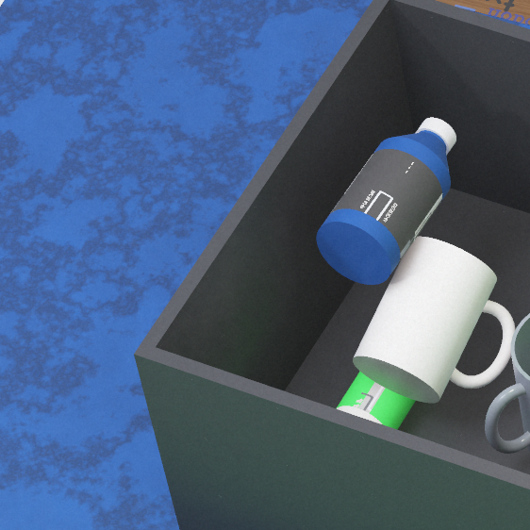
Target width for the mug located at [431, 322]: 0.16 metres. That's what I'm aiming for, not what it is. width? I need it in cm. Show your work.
Depth ≈ 381.6 cm
Edge pixels: (382, 298), (508, 359)
Size in pixels = √((508 - 382)² + (359 - 298)²) = 140 px
Focal length ≈ 4940 px
Actual size = depth · size in pixels / focal length = 381.6 · 140 / 4940 = 10.8 cm
